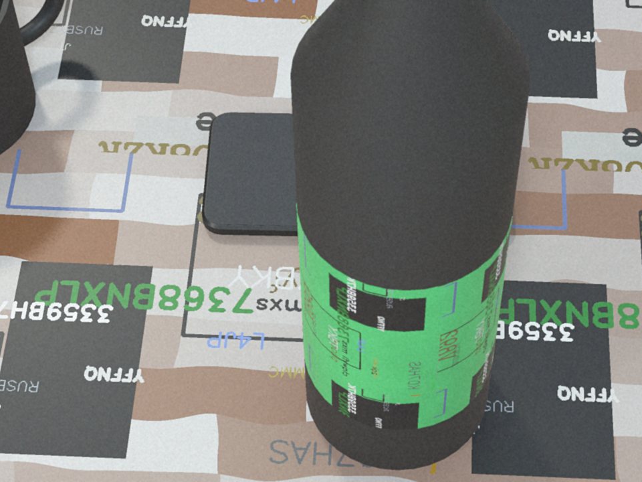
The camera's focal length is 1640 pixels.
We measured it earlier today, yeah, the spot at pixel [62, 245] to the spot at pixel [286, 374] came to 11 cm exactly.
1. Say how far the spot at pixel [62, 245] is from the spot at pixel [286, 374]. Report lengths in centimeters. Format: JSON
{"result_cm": 11}
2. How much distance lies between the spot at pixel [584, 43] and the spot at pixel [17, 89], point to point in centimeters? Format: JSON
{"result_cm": 24.7}
